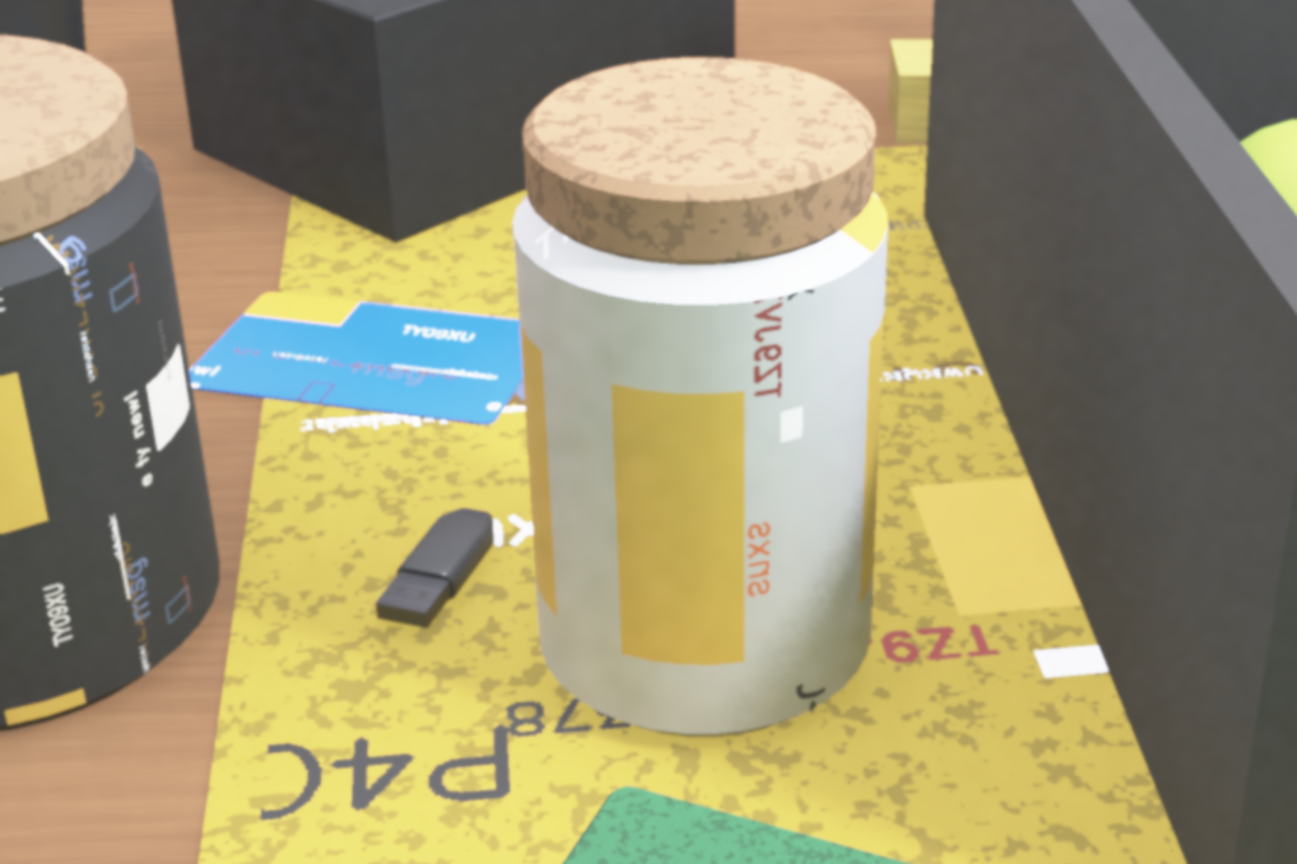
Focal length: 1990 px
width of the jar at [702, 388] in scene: 0.066 m
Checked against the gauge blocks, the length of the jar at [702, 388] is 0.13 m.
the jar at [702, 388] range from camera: 0.347 m
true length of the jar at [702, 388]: 0.13 m
